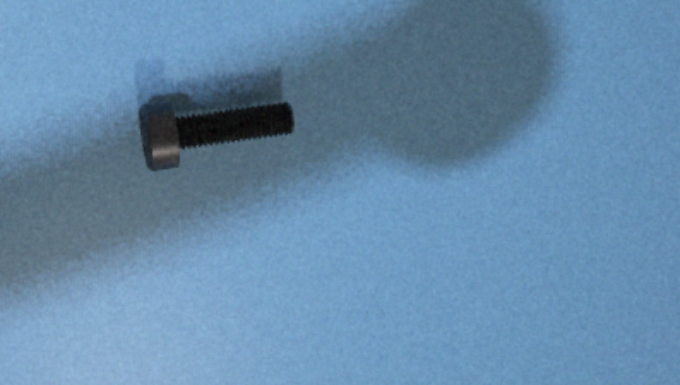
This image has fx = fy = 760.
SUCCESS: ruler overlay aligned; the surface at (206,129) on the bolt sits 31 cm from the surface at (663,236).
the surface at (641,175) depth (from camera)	47.1 cm
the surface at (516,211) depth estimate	44.6 cm
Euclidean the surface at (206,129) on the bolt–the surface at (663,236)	31 cm
